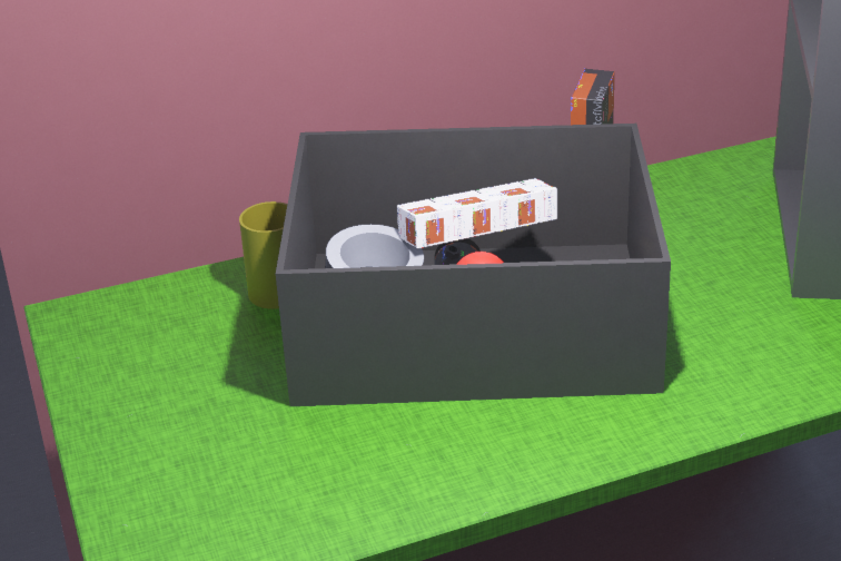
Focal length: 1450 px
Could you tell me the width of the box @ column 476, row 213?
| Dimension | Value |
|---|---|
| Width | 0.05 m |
0.05 m
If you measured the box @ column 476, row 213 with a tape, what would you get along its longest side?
0.18 m
